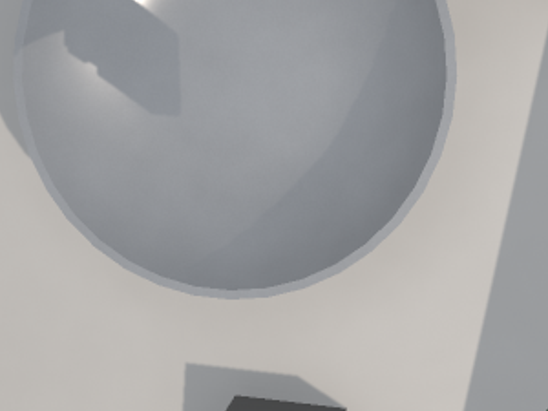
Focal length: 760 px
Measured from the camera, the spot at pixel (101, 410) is 288 mm away.
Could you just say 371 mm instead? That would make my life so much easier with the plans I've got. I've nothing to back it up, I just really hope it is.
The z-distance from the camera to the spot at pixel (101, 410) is 288 mm.
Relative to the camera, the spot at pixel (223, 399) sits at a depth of 280 mm.
